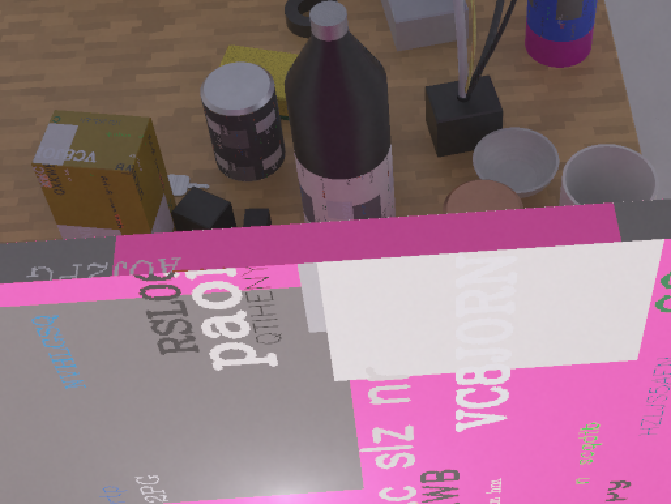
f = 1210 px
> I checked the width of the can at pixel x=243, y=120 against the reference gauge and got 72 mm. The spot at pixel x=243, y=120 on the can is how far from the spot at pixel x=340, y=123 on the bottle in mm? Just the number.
212
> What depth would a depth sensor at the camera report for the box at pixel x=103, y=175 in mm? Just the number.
1083
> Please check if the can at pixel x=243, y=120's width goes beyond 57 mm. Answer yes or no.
Yes
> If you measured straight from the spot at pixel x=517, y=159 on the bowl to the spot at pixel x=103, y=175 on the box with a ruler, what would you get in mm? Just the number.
433
